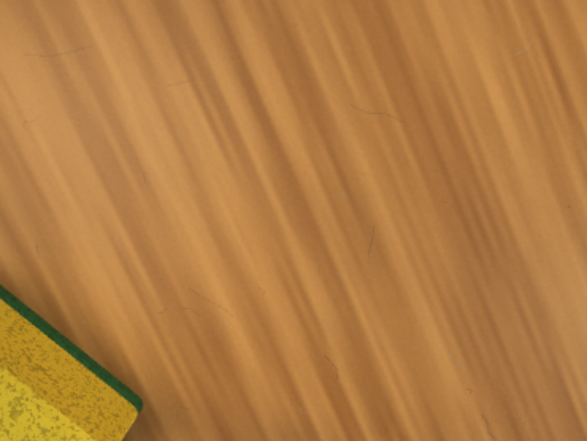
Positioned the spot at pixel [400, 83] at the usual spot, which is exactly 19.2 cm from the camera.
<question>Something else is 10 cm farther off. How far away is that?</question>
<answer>29.2 cm</answer>
